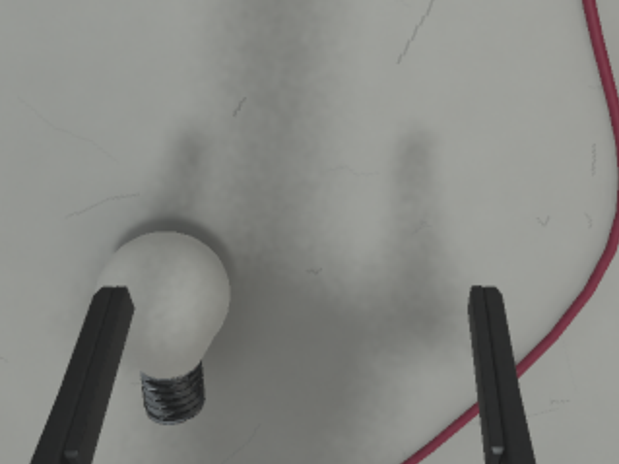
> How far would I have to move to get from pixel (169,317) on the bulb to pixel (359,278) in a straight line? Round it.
6 cm
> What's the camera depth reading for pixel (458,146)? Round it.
20 cm
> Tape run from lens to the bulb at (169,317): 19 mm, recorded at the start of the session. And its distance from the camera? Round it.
19 mm can't be right. It looks like about 19 cm.
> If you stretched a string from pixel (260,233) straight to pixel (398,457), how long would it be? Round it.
9 cm
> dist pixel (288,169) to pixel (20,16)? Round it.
8 cm
